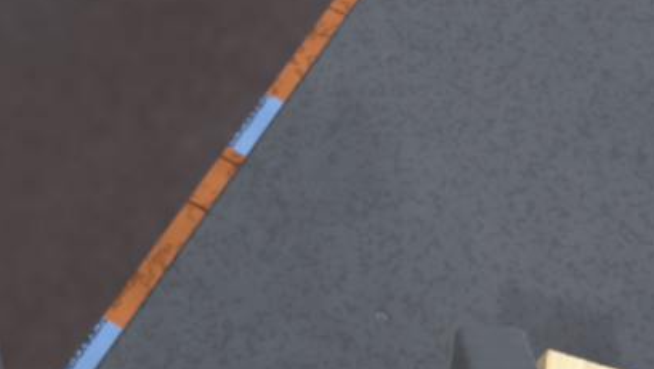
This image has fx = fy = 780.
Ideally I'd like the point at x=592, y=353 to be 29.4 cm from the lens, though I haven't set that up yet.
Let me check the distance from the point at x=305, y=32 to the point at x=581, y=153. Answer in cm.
About 93.6 cm.
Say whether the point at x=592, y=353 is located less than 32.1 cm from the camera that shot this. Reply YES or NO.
YES.
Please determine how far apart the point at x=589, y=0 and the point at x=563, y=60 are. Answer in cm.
About 3.4 cm.
